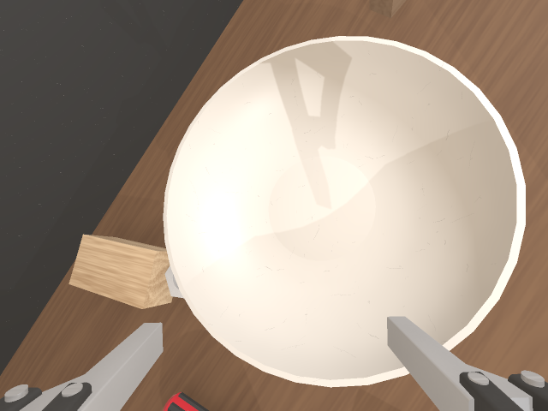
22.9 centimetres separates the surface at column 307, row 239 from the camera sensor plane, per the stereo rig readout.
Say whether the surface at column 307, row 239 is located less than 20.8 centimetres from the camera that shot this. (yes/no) No
